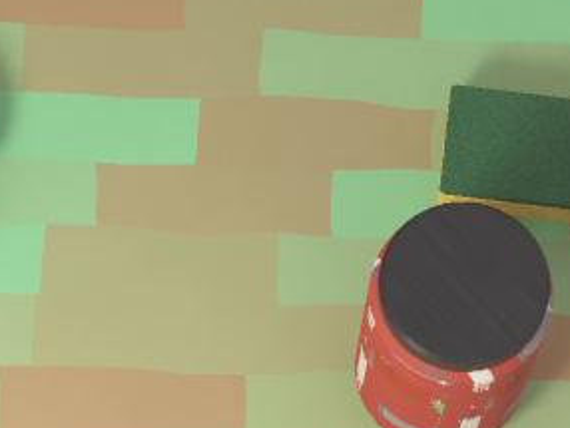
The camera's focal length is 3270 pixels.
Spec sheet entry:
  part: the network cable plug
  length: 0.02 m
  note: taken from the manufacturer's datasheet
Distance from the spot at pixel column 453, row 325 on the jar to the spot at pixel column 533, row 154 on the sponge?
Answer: Around 0.19 m.
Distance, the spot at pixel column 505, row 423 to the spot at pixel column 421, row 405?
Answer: Around 0.09 m.
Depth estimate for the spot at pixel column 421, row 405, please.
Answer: Around 1.54 m.
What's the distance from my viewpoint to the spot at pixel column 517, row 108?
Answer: Around 1.65 m.
